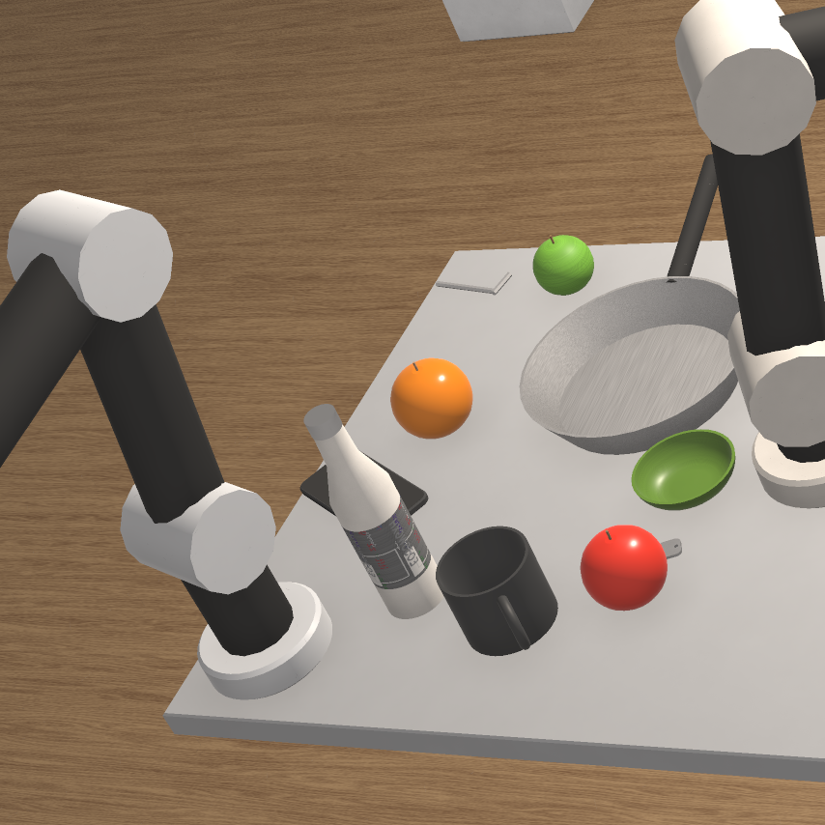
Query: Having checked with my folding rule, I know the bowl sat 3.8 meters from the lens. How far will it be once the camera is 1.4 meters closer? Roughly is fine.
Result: 2.4 meters
